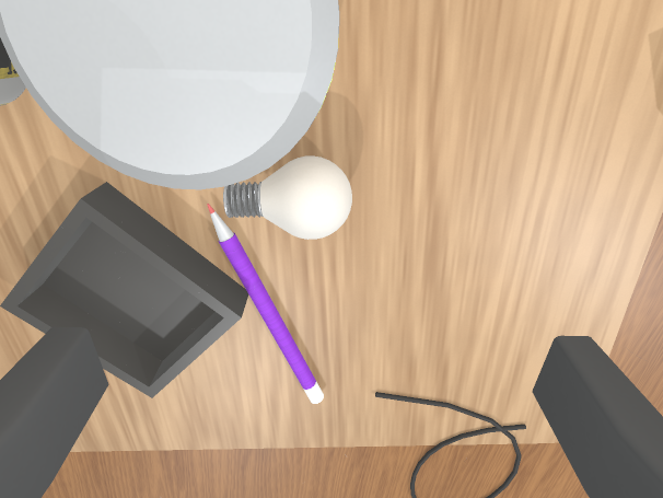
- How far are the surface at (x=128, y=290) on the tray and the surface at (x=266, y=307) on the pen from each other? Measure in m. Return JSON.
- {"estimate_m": 0.081}
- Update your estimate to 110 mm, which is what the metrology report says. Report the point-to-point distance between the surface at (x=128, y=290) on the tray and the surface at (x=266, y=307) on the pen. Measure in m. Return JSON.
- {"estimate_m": 0.11}
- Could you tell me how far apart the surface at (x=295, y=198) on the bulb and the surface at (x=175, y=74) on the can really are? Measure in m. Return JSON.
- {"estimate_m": 0.153}
